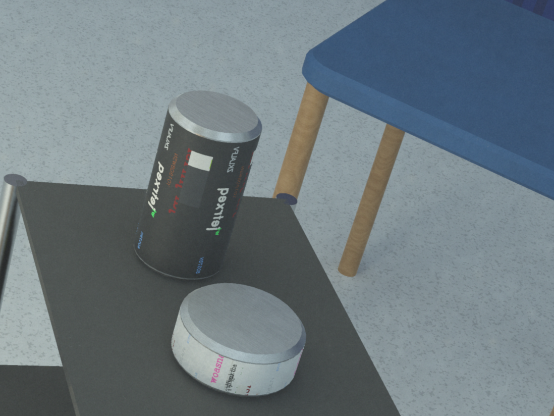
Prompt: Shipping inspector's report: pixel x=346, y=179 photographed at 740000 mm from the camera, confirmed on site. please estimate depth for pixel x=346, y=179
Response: I think there's been a mix-up: it looks like 2415 mm, not 740000 mm.

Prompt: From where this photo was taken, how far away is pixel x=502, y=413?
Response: 1982 mm

